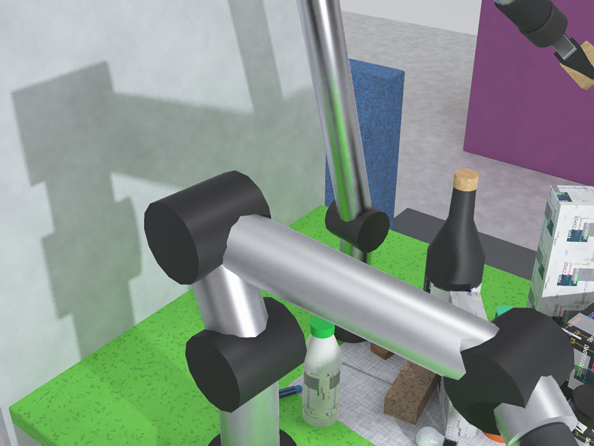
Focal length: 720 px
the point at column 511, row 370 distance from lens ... 63.9 centimeters
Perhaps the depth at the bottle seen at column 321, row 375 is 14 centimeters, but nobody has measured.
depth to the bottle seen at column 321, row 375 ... 88.6 centimeters
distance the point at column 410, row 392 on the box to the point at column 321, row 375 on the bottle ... 13.6 centimeters
